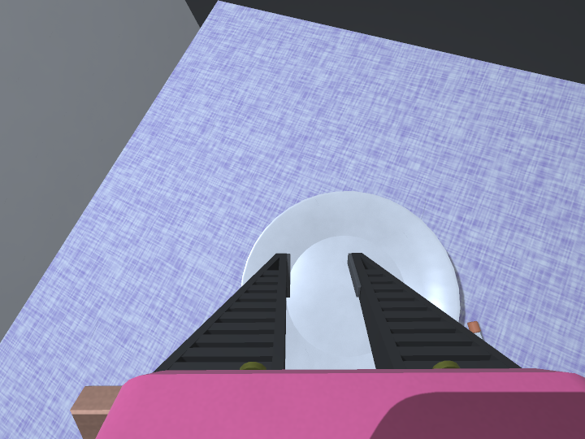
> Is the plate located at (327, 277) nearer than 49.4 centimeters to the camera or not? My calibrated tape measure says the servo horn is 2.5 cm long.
yes
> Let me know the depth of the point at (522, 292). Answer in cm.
37.2
